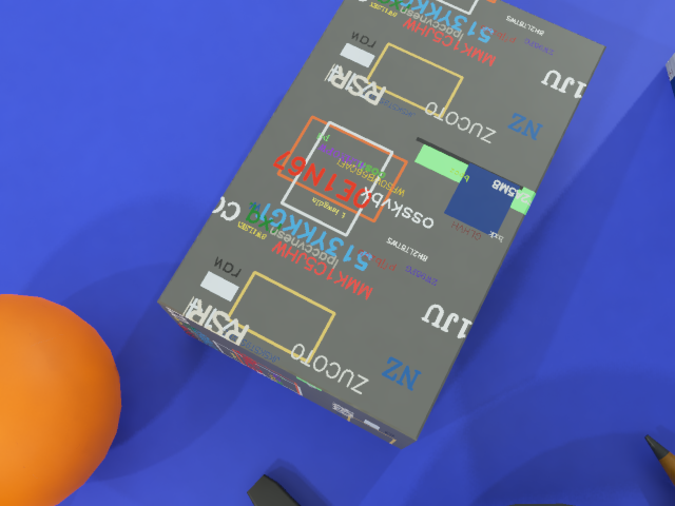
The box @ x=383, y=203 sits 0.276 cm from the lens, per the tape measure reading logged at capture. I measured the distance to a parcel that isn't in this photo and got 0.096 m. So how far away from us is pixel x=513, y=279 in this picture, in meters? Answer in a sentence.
I'd say 0.33 m.
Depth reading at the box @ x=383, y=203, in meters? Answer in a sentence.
That 0.276 cm doesn't fit this picture. I'd estimate 0.276 m.
